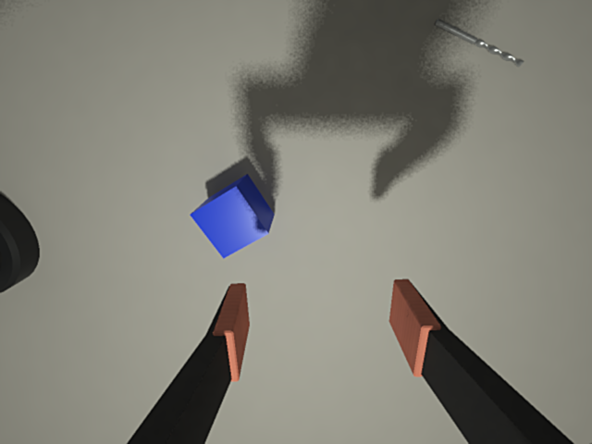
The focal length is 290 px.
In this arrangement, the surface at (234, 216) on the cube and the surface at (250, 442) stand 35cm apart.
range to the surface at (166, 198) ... 27.6cm
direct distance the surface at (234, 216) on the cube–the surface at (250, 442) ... 35cm
